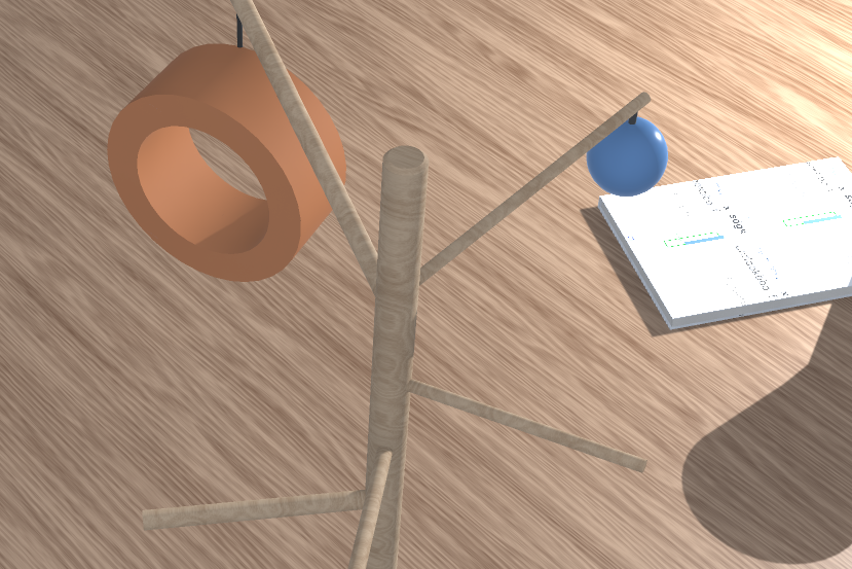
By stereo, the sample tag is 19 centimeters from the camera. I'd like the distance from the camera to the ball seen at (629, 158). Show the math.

True size ~ 3.8 cm
Edges: (599, 185), (662, 135)
Size in the image = sqrt((662 - 599)**2 + (185 - 135)**2) = 80 px
Focal length ~ 1610 px
Depth = focal length * true size / size in the image = 1610 * 3.8 / 80 = 76.5 cm
